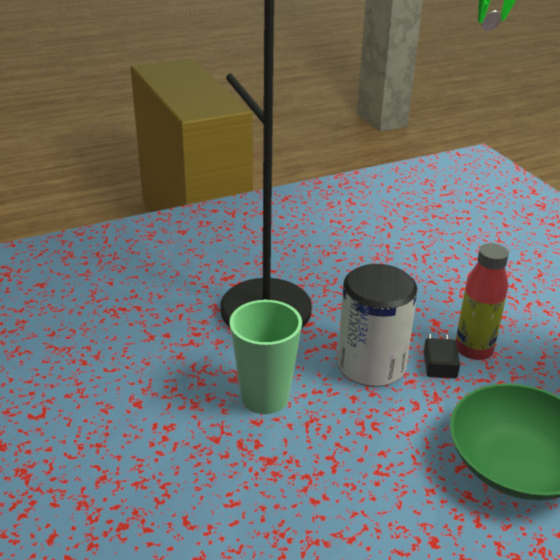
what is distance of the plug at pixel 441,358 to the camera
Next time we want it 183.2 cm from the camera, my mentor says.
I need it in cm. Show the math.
Physical size ≈ 3.6 cm
Opposite edges: (424, 355), (458, 357)
Size in the image = √((458 − 424)² + (357 − 355)²) = 34 px
Focal length ≈ 780 px
Depth = focal length × physical size ÷ size in the image = 780 × 3.6 ÷ 34 = 82.6 cm
